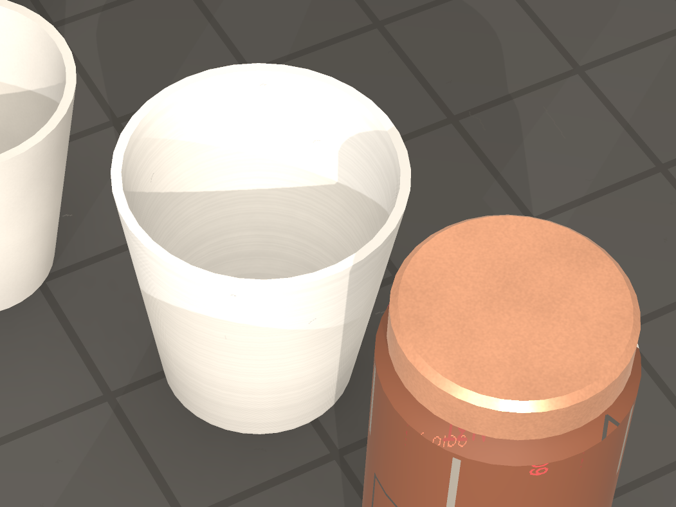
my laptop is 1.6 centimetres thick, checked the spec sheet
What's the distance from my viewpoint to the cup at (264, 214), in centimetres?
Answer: approximately 71.4 centimetres
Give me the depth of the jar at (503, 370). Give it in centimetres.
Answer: approximately 54.7 centimetres
